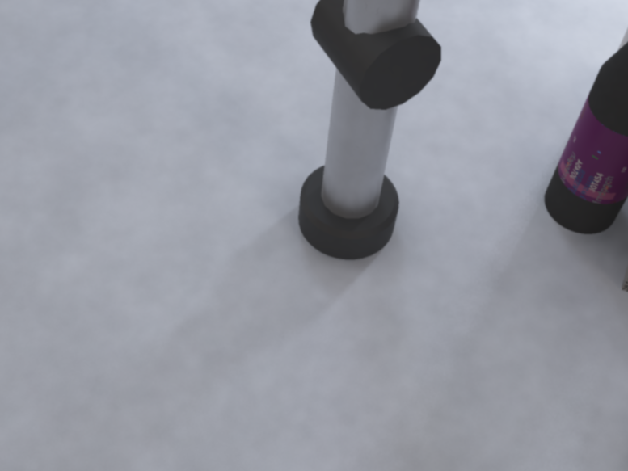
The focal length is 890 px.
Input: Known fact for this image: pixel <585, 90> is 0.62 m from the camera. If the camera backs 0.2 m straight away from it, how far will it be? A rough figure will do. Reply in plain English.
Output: It works out to 0.82 m.
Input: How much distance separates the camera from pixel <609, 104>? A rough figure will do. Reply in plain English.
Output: The camera is 0.47 m from pixel <609, 104>.
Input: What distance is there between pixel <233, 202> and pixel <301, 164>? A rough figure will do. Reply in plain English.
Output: Straight line: 0.05 m.
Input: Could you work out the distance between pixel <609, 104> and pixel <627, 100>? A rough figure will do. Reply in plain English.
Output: I get 0.01 m.
